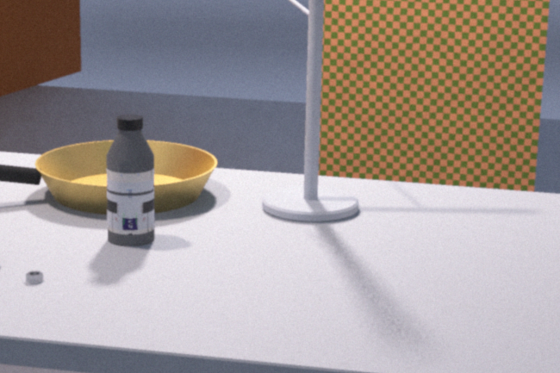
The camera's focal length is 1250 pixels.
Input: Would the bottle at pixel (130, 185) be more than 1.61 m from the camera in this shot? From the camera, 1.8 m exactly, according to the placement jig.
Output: yep
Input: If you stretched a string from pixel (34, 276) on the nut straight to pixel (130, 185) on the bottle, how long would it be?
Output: It comes to 0.21 m.
